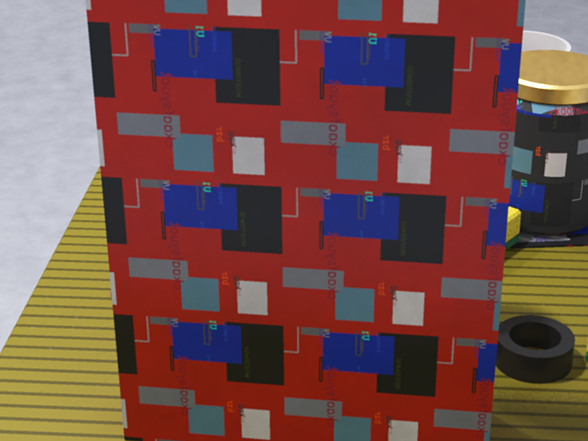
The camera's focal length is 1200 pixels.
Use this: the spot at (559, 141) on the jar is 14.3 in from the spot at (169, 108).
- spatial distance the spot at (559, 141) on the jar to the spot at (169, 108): 14.3 in.
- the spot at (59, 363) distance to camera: 29.6 in.
